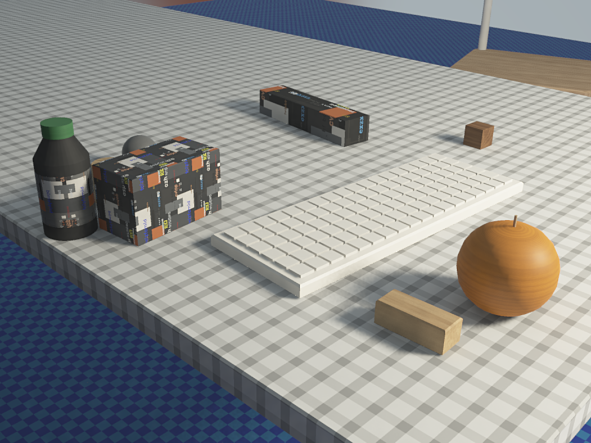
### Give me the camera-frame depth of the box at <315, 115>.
39 inches

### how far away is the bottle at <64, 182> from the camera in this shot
26.7 inches

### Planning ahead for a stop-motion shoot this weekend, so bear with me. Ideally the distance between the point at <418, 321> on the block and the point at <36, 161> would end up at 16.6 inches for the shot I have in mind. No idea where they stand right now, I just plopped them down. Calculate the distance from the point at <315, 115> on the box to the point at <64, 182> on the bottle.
16.4 inches

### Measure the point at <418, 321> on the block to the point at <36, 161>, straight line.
15.4 inches

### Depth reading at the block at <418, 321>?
21.5 inches

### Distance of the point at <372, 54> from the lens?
58 inches

